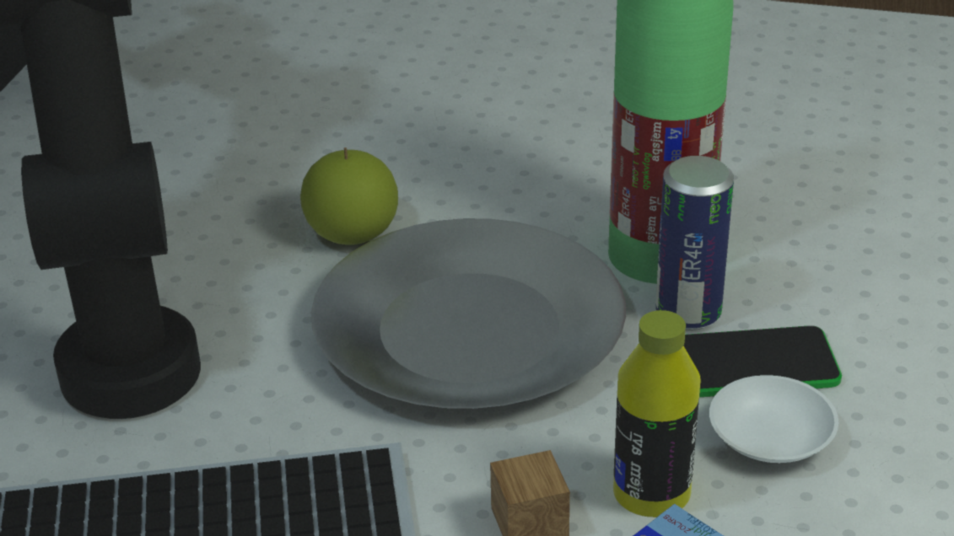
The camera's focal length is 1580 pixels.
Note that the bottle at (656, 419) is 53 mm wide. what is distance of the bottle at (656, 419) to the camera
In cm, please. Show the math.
Actual span ≈ 5.3 cm (your figure)
Endpoints: (616, 411), (696, 415)
Span in the image = sqrt((696 - 616)^2 + (415 - 411)^2) = 80 px
Depth = focal length * actual span / span in the image = 1580 * 5.3 / 80 = 104.7 cm
